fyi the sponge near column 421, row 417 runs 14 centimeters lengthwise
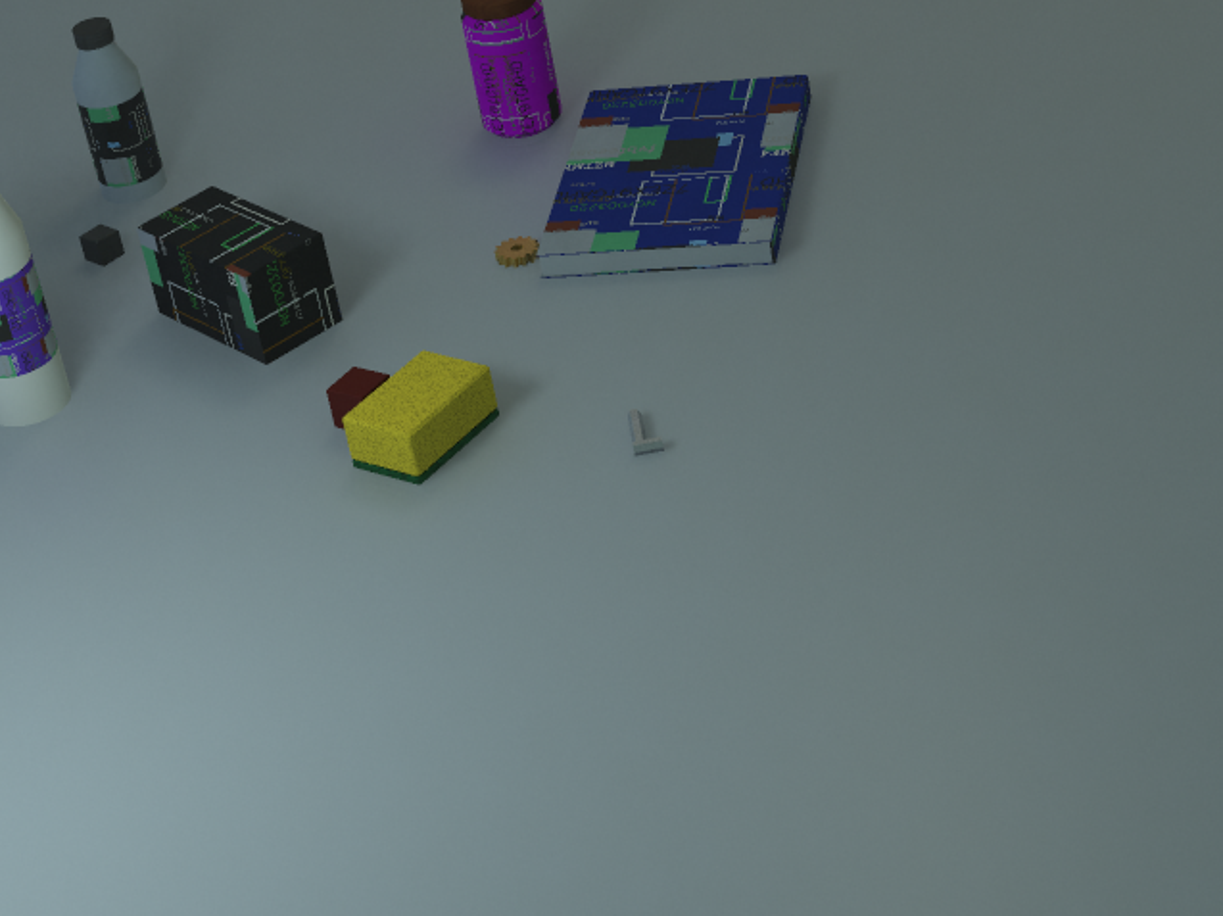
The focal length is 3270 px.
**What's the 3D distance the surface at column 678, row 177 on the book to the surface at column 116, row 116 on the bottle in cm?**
59 centimeters

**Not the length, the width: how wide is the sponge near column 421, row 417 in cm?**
9 centimeters

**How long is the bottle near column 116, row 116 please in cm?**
20 centimeters

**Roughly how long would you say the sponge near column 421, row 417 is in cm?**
14 centimeters

